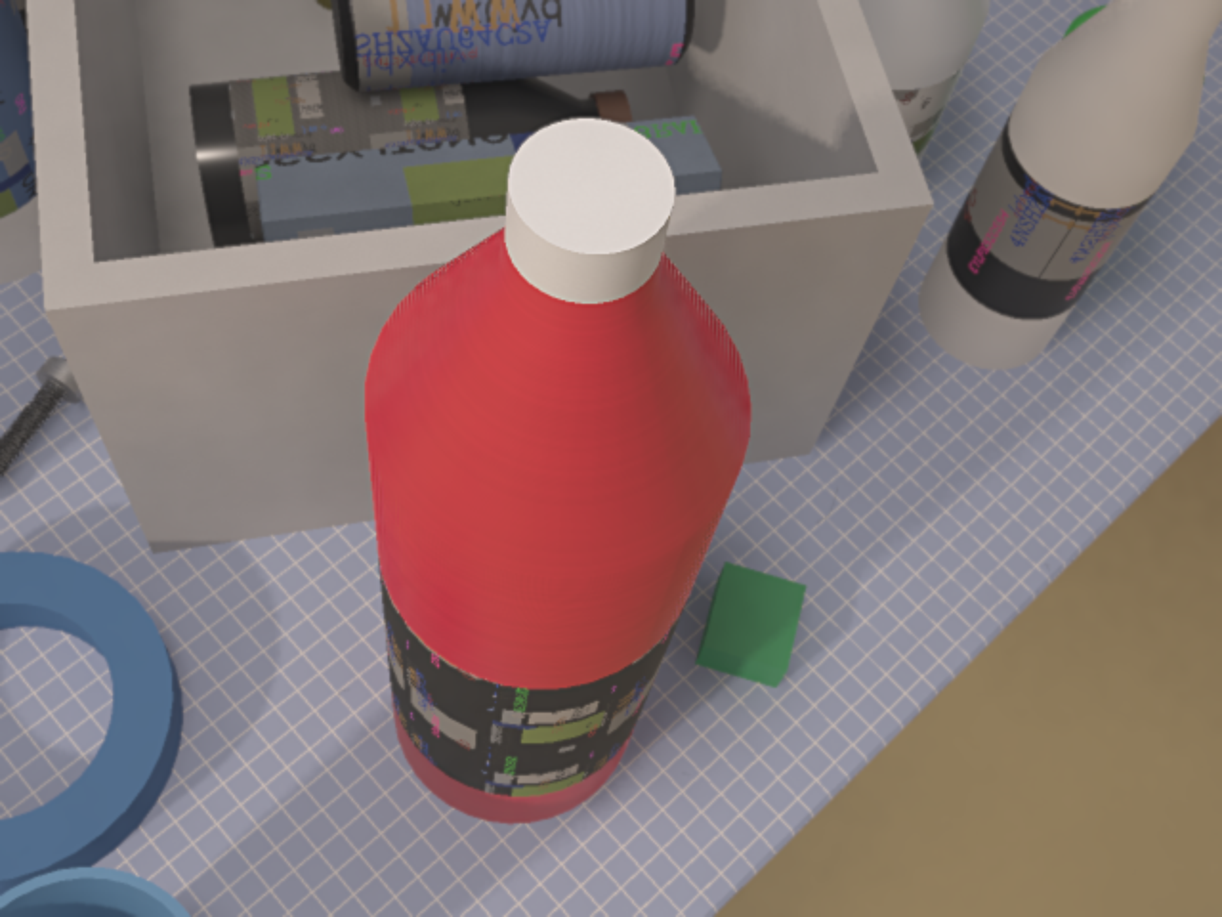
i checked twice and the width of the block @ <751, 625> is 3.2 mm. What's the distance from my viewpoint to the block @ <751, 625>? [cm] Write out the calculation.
3.2 mm can't be right, so I'll go by the picture.
True size: about 3.2 cm
Endpoints: (709, 613), (793, 636)
Apparent size = sqrt((793 - 709)^2 + (636 - 613)^2) = 87 px
Focal length: about 1470 px
Distance = focal length * true size / apparent size = 1470 * 3.2 / 87 = 54.1 cm
